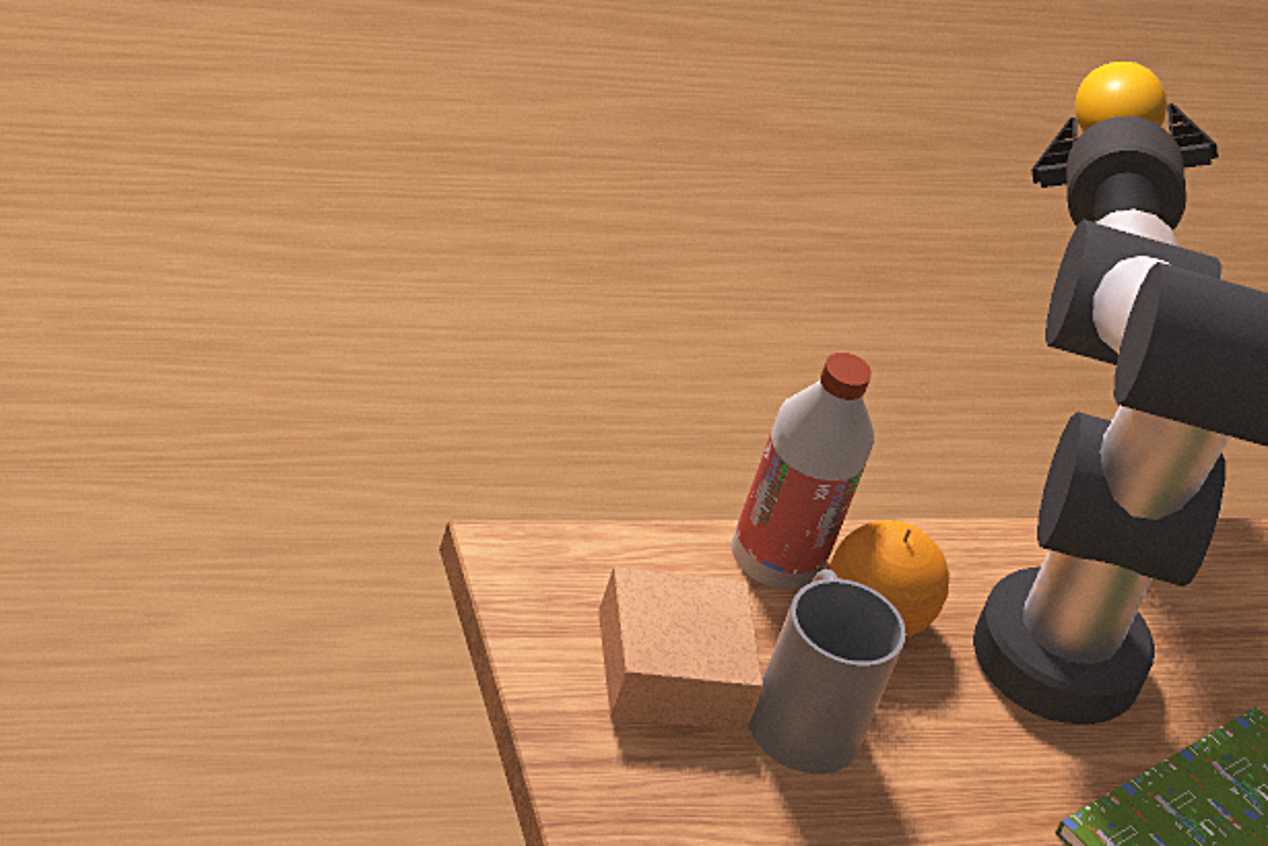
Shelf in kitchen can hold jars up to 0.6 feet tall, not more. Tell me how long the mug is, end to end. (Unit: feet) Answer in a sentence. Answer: The true length of the mug, not its pixel size, is 0.4 feet.
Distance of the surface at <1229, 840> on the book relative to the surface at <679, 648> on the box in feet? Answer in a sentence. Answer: The vector from the surface at <679, 648> on the box to the surface at <1229, 840> on the book has a length of 1.2 feet.
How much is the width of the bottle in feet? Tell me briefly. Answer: The true width of the bottle is 0.2 feet.
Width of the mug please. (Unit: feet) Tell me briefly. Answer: The width of the mug is 0.2 feet.
